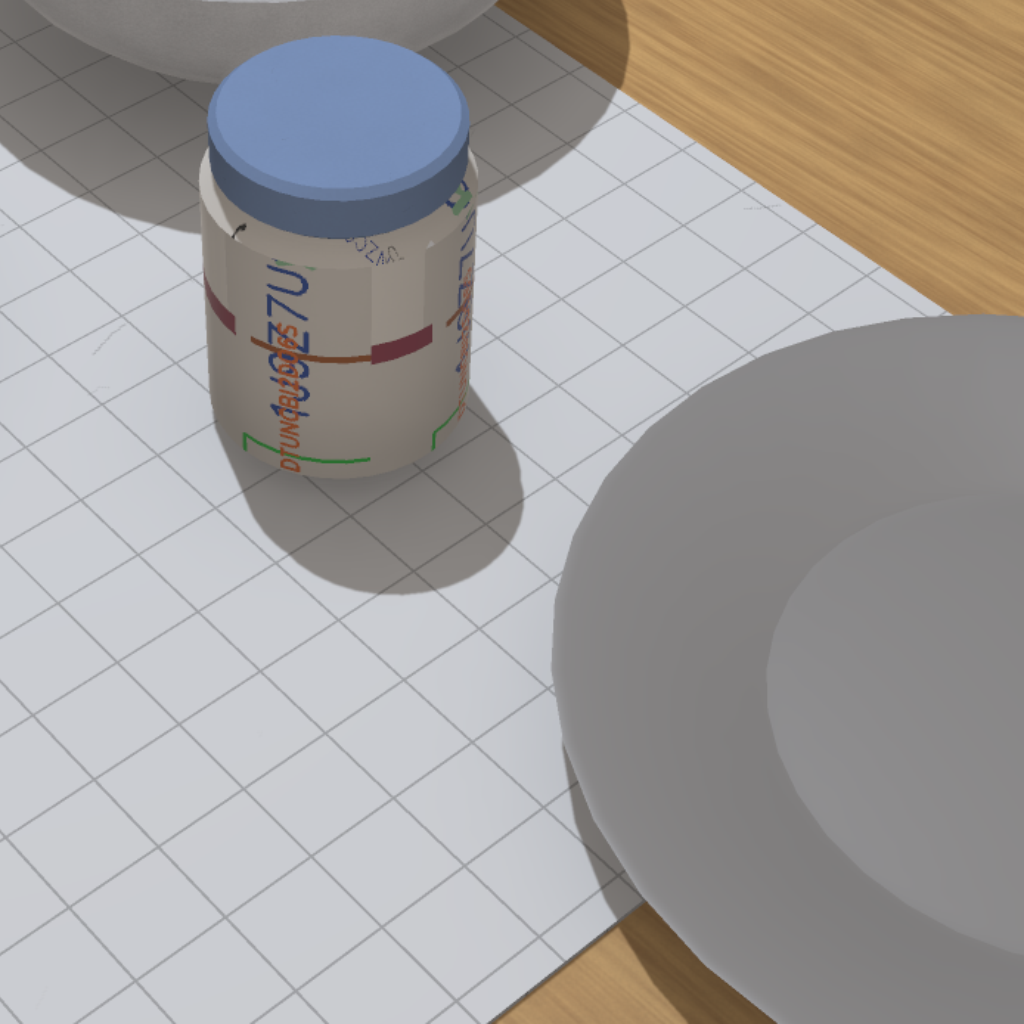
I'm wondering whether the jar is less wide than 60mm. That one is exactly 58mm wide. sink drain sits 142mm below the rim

Yep.

